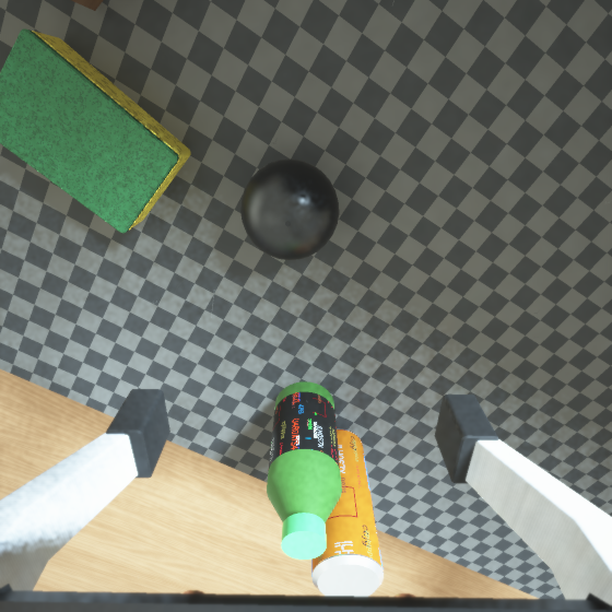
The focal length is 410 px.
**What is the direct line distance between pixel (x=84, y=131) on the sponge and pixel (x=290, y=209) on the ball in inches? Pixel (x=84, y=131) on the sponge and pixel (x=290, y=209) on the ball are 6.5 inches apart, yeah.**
6.5

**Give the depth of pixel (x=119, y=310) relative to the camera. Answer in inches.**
16.5

